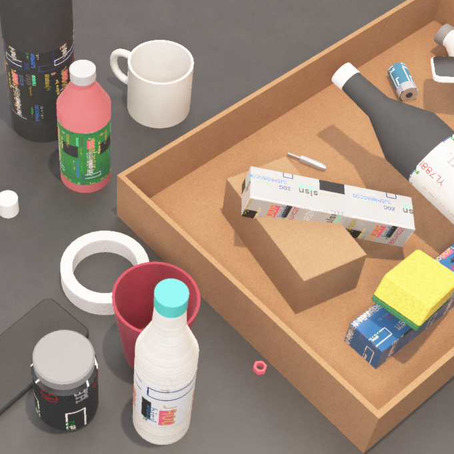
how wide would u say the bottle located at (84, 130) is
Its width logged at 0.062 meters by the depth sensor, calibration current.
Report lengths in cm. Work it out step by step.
True span = 6.2 cm (as stated)
There's nothing to calculate: the width is 6.2 cm.
